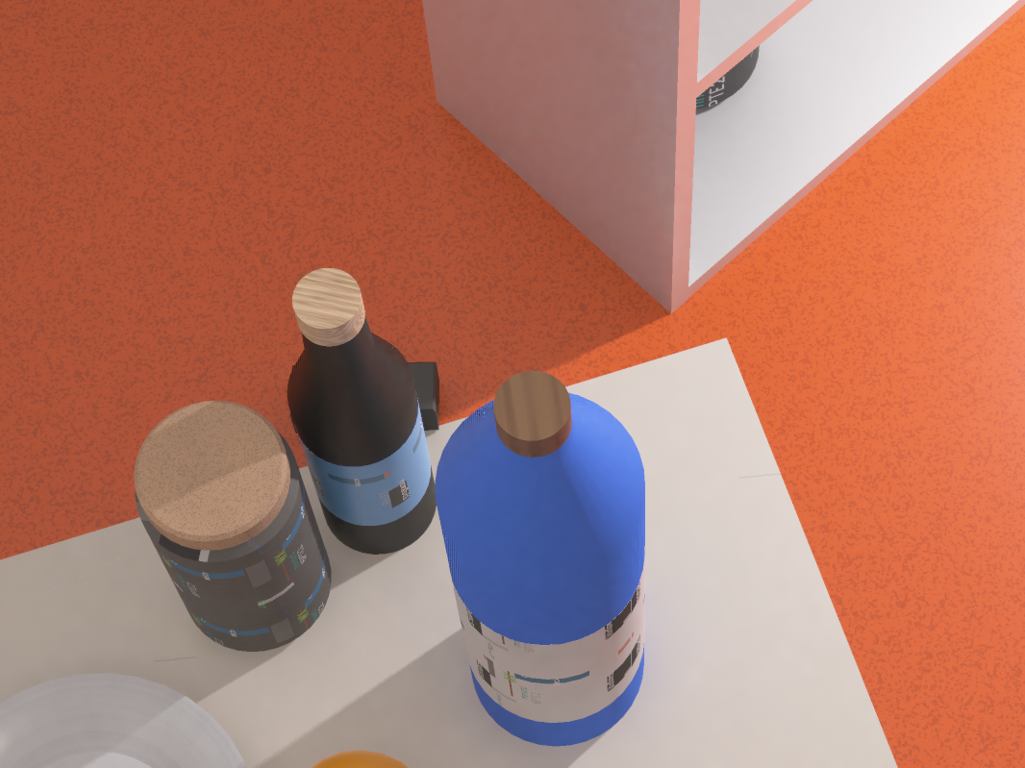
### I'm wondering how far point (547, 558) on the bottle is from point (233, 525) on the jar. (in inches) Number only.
7.1

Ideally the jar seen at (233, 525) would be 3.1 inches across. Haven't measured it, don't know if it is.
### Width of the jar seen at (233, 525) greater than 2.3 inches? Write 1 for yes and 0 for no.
1

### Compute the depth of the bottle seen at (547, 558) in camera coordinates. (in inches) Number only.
37.3

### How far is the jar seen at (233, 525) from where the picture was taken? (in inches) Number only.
41.5

